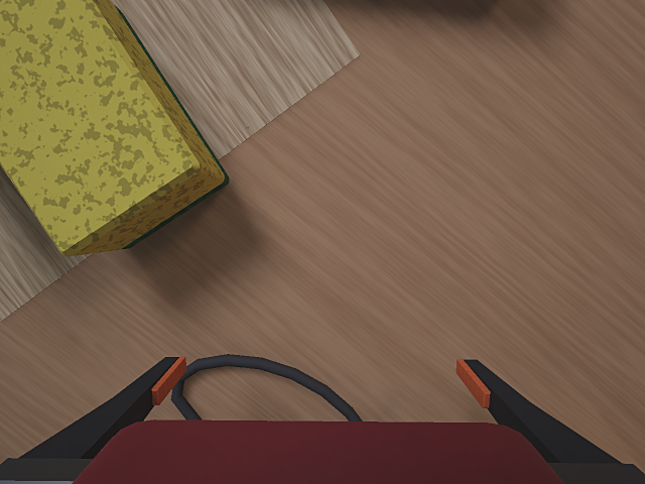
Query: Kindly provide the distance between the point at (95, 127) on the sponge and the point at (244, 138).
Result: From the point at (95, 127) on the sponge to the point at (244, 138) it is 5.5 centimetres.
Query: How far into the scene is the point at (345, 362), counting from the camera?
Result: The point at (345, 362) is at a depth of 15.2 centimetres.
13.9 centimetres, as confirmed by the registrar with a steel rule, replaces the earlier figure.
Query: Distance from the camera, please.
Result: Seen from the camera, the point at (345, 362) lies at a depth of 13.9 centimetres.
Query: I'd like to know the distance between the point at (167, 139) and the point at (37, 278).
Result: As the crow flies, the point at (167, 139) to the point at (37, 278) is 9.2 centimetres.
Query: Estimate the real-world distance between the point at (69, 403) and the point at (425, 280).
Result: The 3D distance between the point at (69, 403) and the point at (425, 280) comes to 15.7 centimetres.
